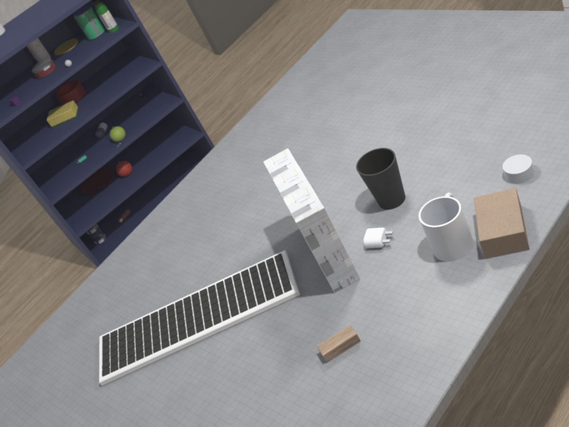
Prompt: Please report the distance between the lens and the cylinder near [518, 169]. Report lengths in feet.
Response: 4.8

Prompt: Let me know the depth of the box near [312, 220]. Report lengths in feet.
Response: 4.4

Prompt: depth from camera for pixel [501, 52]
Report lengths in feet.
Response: 5.9

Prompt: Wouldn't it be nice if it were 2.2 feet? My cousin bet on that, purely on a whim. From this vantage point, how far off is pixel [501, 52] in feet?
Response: 5.9

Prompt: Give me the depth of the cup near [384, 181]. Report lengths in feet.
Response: 4.9

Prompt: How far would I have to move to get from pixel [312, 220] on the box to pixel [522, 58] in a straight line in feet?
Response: 2.4

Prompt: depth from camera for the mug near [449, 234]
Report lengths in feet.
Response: 4.4

